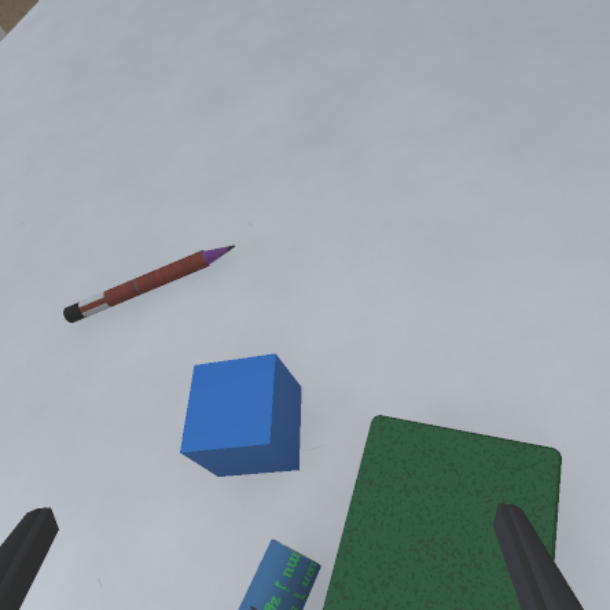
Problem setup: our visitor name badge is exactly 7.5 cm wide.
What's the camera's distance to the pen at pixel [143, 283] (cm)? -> 31
